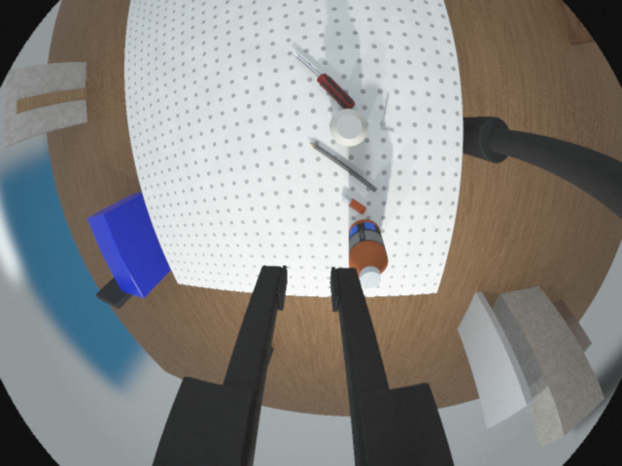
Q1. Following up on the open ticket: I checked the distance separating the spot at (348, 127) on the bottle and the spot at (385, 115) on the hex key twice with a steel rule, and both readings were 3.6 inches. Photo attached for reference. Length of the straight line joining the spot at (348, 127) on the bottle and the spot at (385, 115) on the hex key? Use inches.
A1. 3.6 inches.

